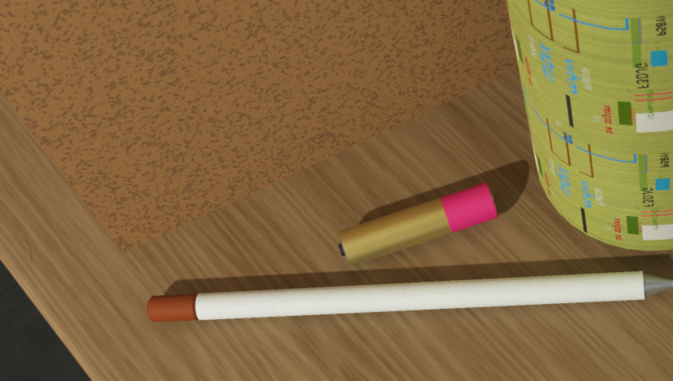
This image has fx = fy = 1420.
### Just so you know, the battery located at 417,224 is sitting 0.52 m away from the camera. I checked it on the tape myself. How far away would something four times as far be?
2.08 m

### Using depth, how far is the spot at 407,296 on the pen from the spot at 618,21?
0.159 m

